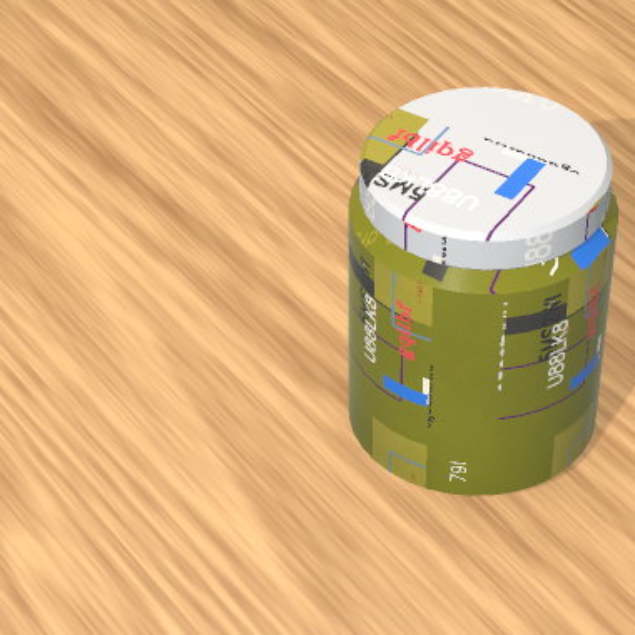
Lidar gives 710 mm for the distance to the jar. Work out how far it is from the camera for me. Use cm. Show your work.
Depth = 71.0 cm (your figure)
No estimate is needed, so the answer is 71.0 cm.
